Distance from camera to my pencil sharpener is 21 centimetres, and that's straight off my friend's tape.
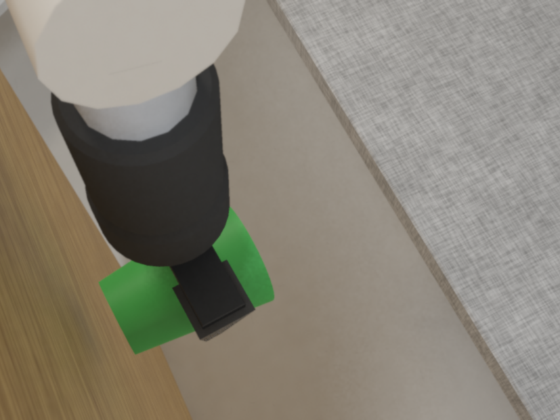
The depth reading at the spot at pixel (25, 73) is 160.4 centimetres.
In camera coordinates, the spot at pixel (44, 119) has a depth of 156 centimetres.
